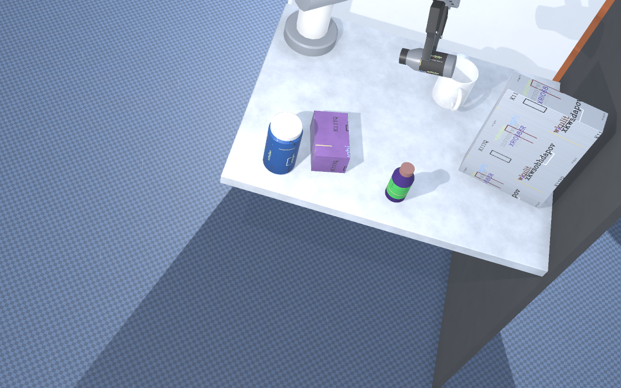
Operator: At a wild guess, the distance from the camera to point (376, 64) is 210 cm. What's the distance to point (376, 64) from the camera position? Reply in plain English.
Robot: I'd say 179 cm.
